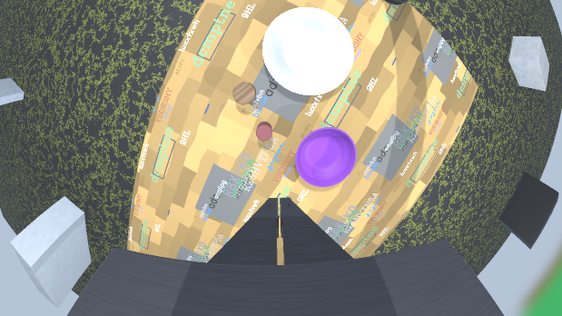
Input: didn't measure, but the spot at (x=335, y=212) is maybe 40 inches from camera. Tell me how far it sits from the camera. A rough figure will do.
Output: 17 inches.
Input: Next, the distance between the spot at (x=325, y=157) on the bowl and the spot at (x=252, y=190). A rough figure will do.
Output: 6 inches.
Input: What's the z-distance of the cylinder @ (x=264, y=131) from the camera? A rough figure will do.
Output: 13 inches.
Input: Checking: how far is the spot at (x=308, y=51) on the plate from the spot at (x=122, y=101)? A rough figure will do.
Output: 45 inches.
